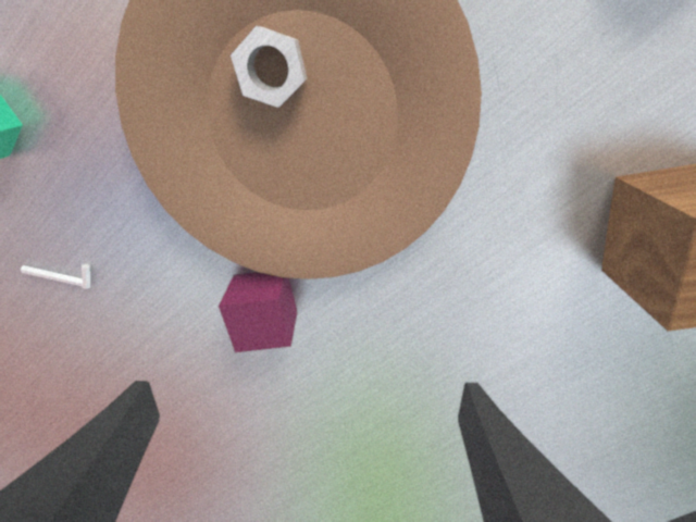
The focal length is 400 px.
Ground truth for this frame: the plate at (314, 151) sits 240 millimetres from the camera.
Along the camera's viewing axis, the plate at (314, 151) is 240 millimetres out.
